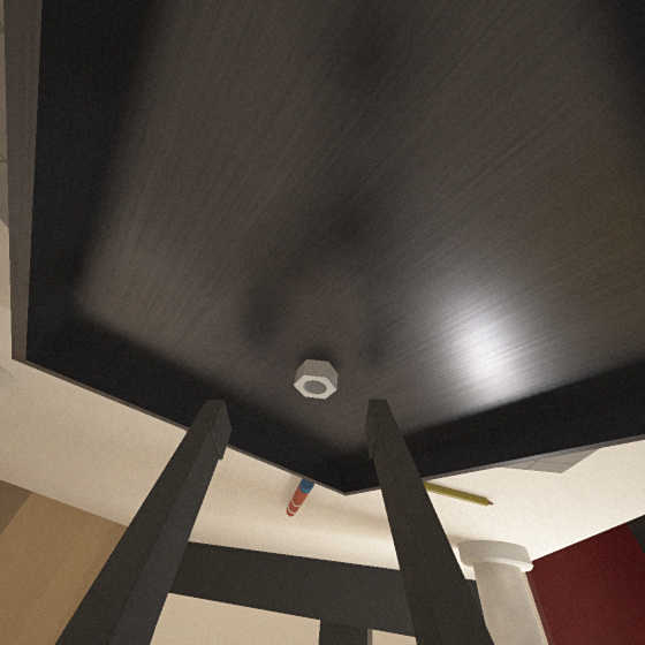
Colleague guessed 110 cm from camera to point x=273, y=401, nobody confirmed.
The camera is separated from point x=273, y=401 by 17 cm.
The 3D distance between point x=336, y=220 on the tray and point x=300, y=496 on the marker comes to 29 cm.
